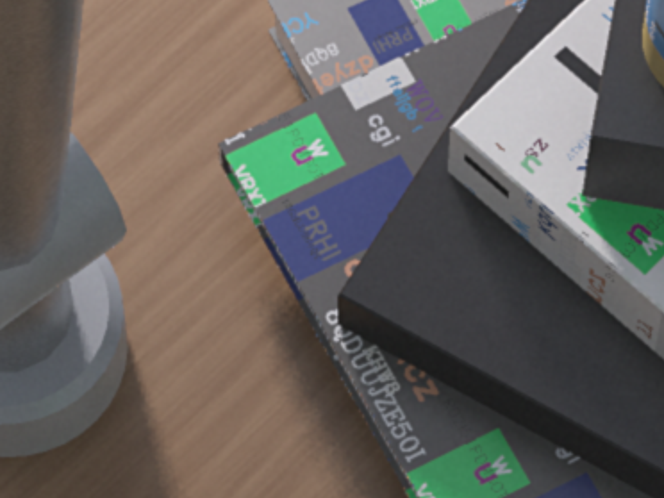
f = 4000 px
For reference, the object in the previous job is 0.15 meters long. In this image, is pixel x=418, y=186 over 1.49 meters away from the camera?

no

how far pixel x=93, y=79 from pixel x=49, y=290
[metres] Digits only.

0.145

